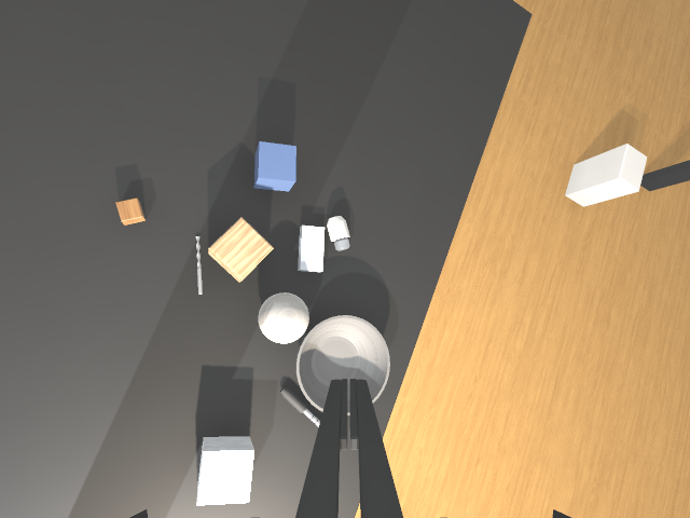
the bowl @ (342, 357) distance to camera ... 0.514 metres
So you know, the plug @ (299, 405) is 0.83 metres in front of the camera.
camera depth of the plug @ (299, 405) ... 0.83 metres
